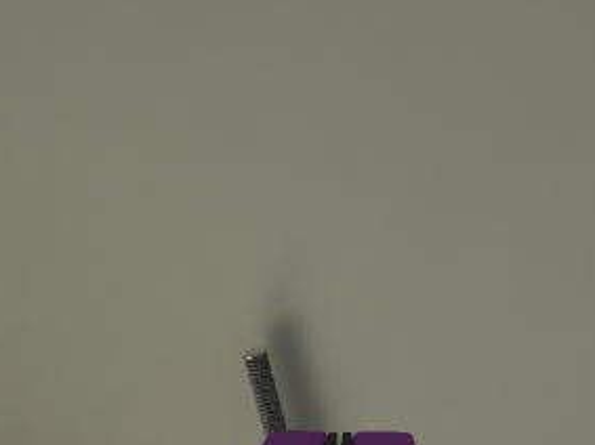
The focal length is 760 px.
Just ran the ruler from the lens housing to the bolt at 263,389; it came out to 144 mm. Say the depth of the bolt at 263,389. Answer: 144 mm
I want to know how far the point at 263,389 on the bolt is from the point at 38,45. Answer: about 74 mm
